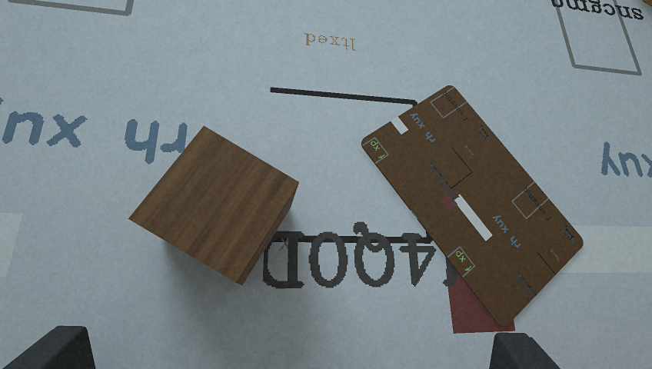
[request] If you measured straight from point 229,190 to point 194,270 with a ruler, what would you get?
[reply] Going straight from point 229,190 to point 194,270 covers 1.5 inches.
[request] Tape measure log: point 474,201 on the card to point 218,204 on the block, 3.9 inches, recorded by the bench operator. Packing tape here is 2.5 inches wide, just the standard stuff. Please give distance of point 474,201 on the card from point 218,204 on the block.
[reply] A string stretched from point 474,201 on the card to point 218,204 on the block would measure 3.9 inches.
